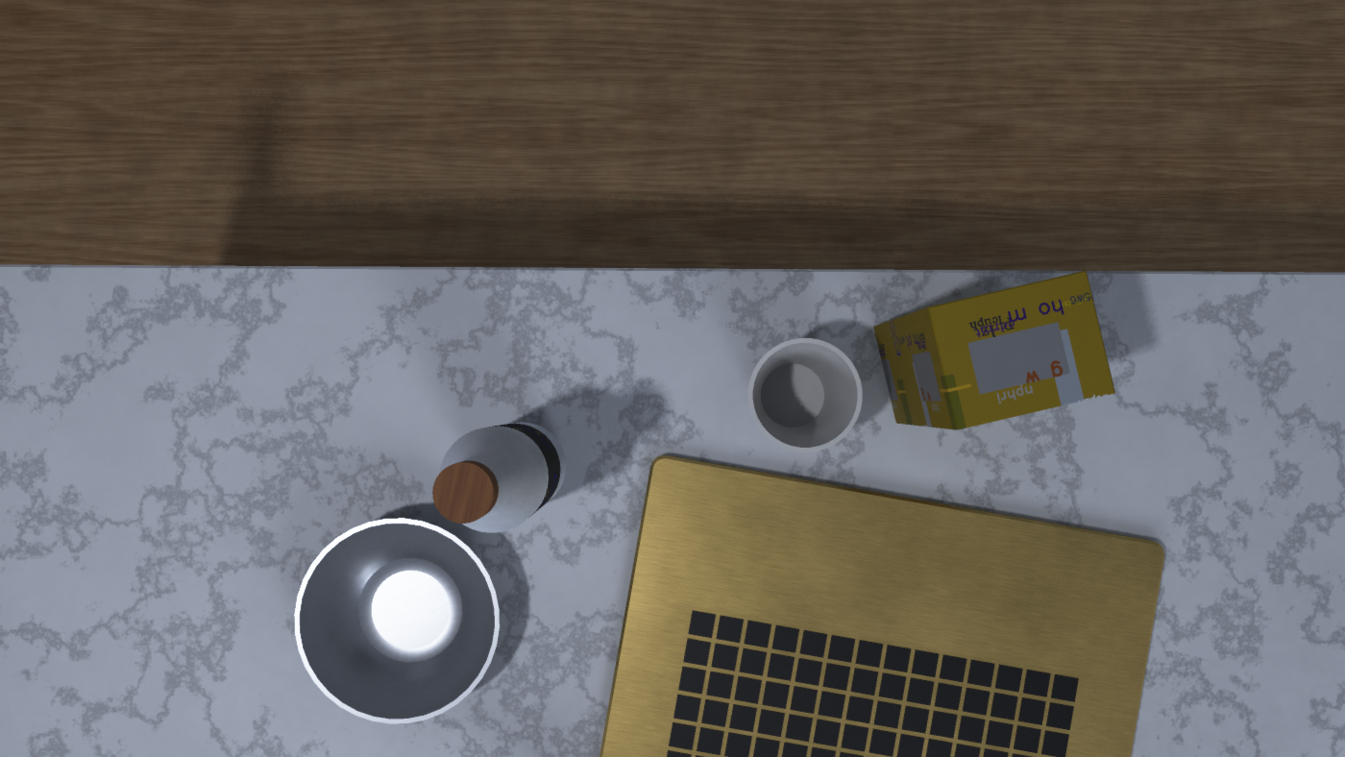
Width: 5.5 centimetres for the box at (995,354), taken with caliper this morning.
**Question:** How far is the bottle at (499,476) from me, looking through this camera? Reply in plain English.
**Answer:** The camera is 50.3 centimetres from the bottle at (499,476).

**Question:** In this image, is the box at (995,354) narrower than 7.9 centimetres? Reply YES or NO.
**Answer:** YES

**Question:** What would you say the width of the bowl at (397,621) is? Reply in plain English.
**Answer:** 10.7 centimetres wide.

